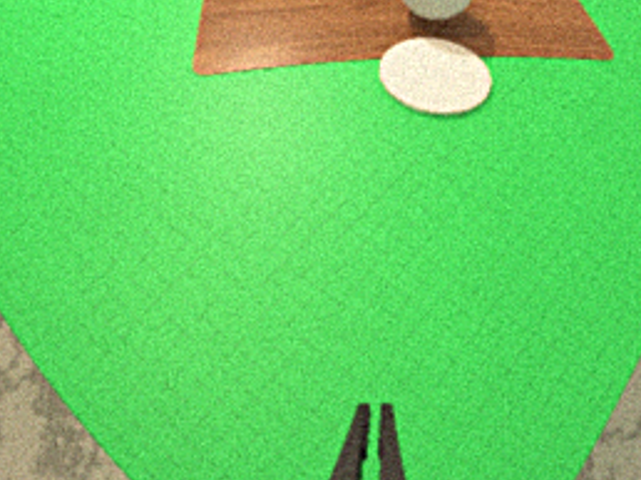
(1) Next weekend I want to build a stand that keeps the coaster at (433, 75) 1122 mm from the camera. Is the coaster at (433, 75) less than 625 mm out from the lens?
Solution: yes
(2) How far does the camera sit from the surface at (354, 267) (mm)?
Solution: 329 mm
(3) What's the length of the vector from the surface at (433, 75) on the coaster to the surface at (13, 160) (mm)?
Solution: 370 mm
